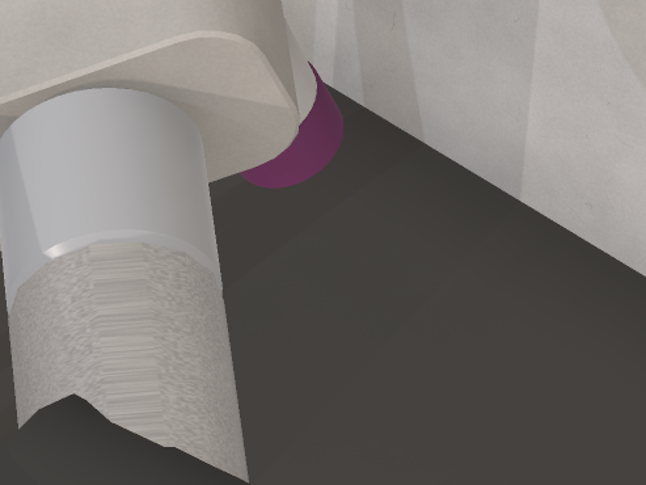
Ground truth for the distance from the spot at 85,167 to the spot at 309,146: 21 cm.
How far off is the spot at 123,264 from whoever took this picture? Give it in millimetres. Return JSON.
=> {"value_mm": 837}
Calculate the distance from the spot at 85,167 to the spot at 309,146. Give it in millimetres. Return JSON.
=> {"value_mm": 210}
